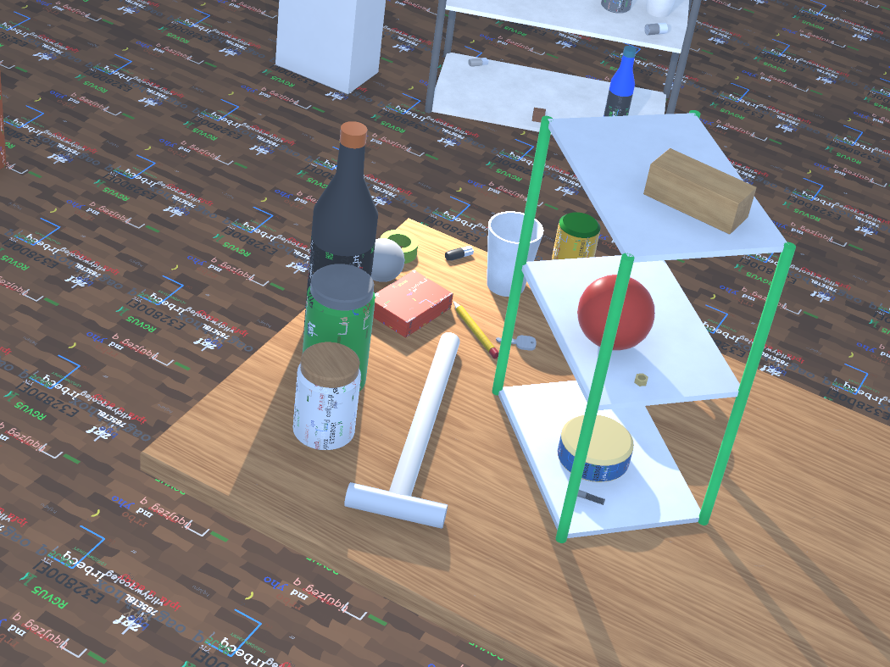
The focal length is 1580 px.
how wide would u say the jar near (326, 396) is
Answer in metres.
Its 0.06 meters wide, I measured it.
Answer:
0.06 meters
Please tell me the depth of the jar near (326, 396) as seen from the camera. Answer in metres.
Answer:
1.52 meters
